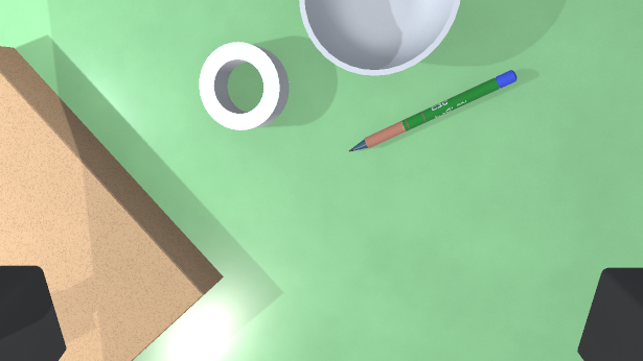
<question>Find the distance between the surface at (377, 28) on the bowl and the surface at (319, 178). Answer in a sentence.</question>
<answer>From the surface at (377, 28) on the bowl to the surface at (319, 178) it is 98 millimetres.</answer>
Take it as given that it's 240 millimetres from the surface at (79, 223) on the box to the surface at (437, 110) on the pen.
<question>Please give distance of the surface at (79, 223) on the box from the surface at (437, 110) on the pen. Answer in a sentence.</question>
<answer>The straight-line distance between the surface at (79, 223) on the box and the surface at (437, 110) on the pen is 240 millimetres.</answer>
